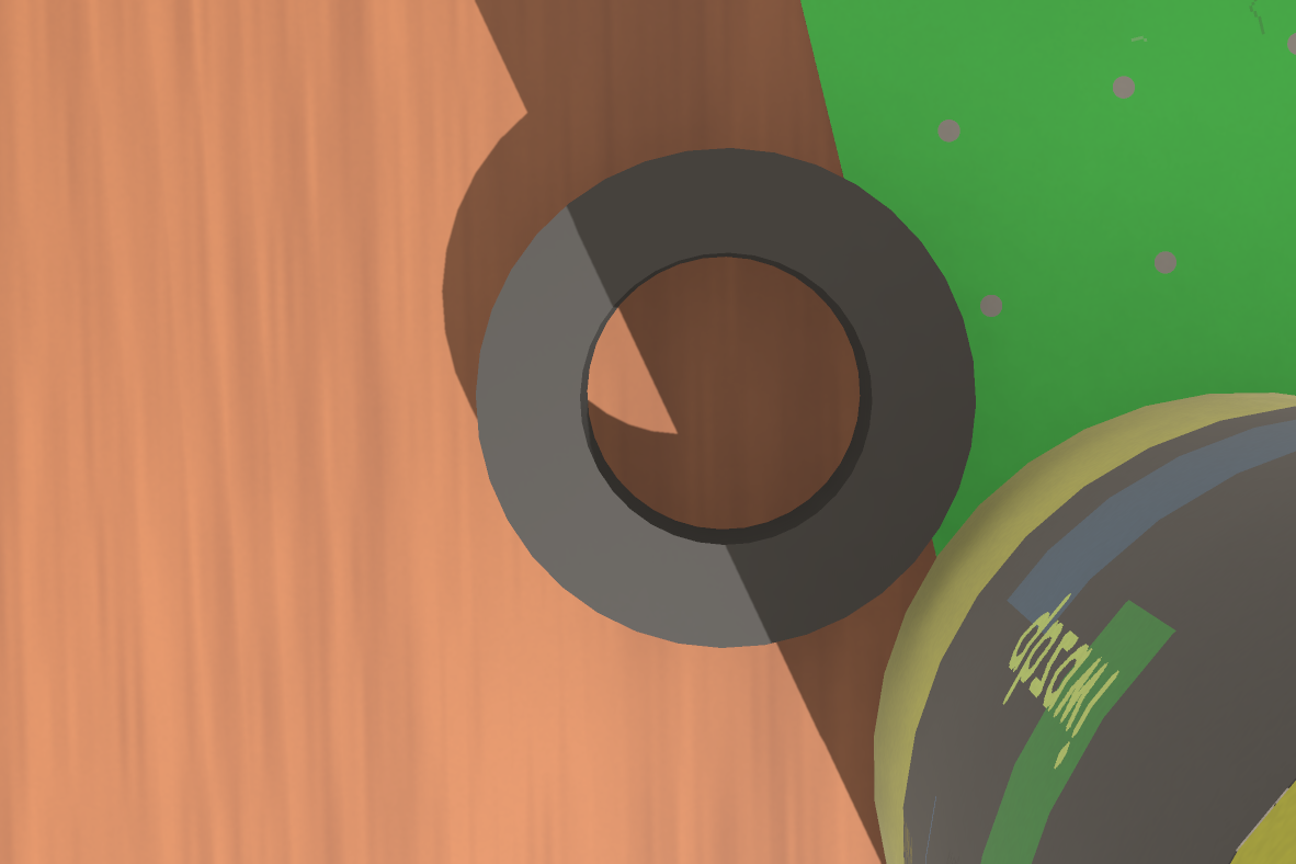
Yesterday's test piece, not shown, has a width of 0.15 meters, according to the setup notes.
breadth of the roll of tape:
0.05 meters
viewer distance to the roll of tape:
0.26 meters
